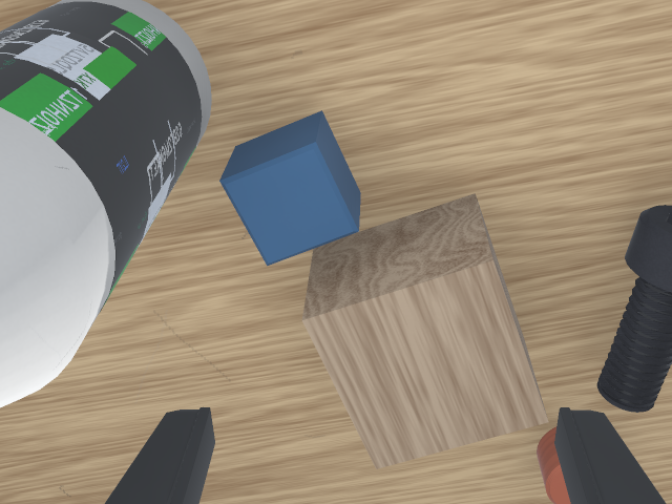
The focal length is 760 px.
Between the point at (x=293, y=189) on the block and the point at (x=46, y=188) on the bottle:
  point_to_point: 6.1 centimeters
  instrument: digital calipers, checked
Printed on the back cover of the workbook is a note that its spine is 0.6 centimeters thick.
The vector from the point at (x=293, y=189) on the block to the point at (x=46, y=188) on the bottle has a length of 6.1 centimeters.
